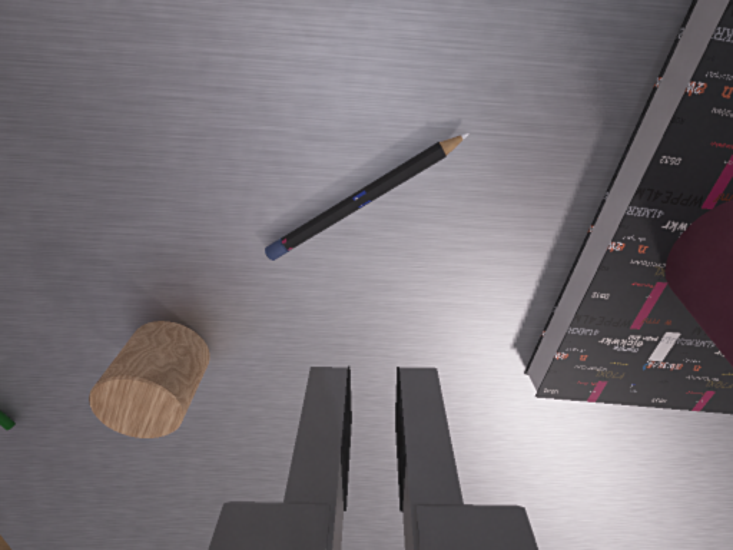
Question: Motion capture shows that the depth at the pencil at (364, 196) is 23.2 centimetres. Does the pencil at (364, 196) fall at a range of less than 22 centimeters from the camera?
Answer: No.

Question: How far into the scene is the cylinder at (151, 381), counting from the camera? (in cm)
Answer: 24.2 centimeters.

